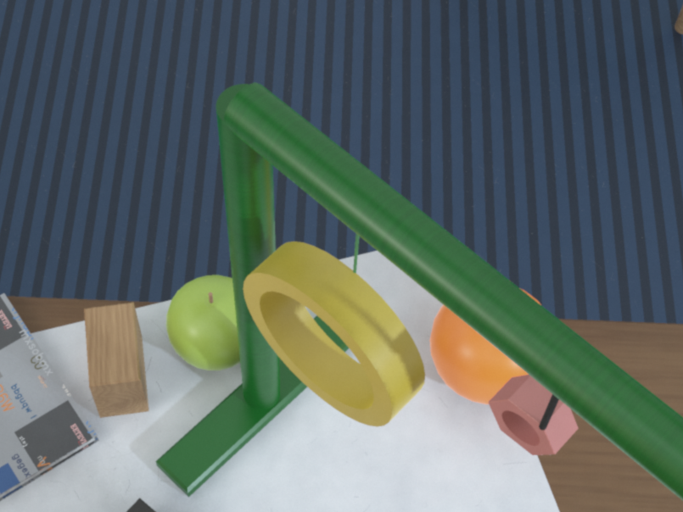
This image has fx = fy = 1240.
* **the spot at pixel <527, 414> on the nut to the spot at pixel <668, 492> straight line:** 29.7 cm
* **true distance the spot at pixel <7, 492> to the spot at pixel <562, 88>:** 134.6 cm
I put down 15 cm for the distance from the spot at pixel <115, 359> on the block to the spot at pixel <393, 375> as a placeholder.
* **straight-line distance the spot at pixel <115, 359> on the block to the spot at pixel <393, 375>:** 25.9 cm
